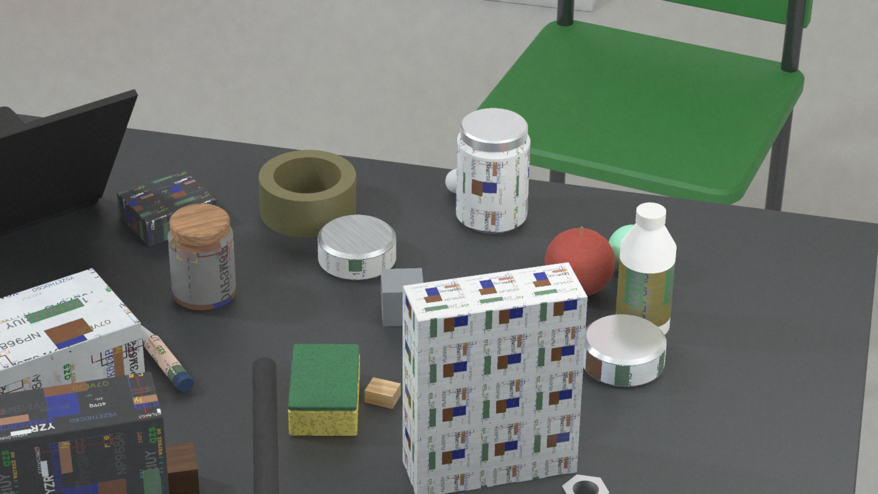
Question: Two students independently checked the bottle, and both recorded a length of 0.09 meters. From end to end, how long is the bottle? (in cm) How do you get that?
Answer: Actual size = 9.0 cm, as given
Answer: 9.0 cm
